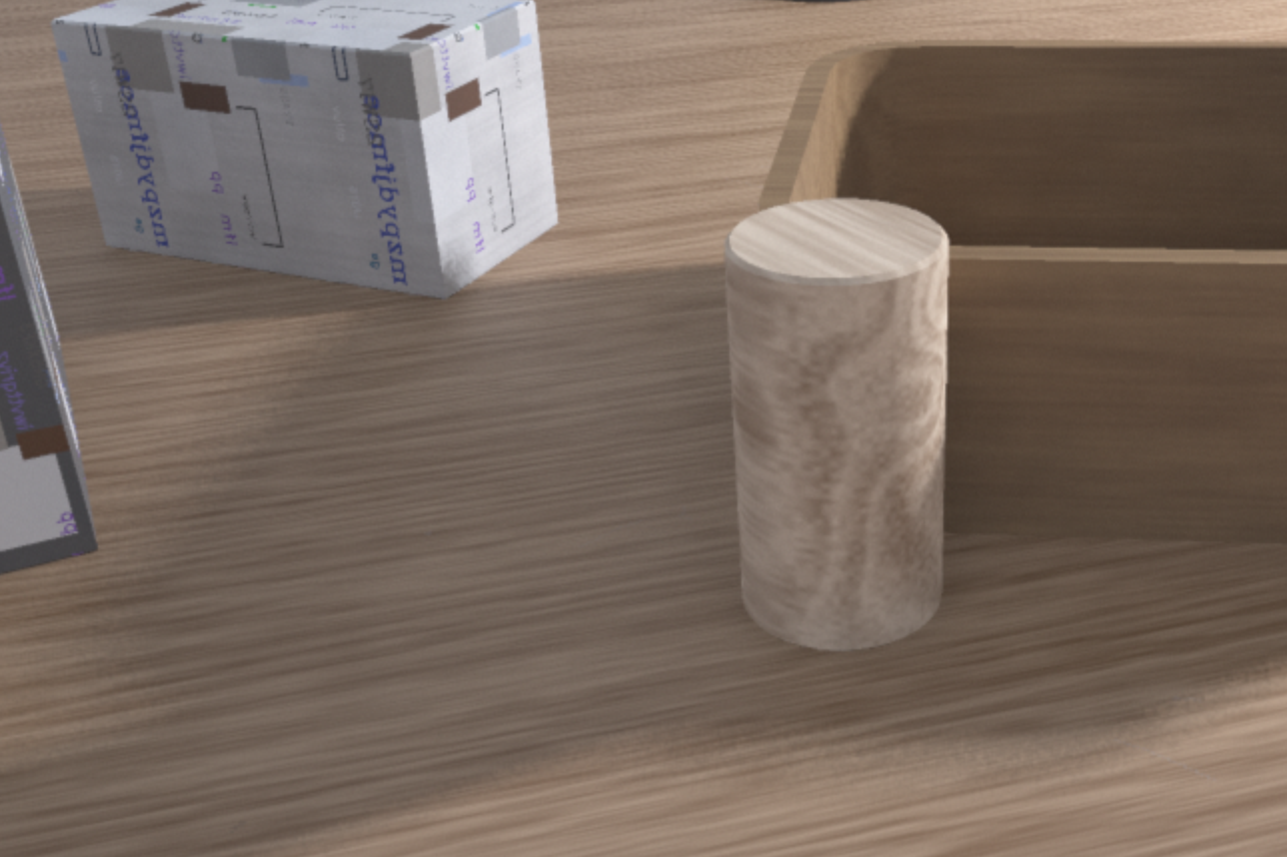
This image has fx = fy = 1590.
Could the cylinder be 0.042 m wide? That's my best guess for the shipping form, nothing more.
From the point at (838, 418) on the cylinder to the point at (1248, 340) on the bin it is 0.088 m.
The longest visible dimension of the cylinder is 0.084 m.
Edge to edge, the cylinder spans 0.038 m.
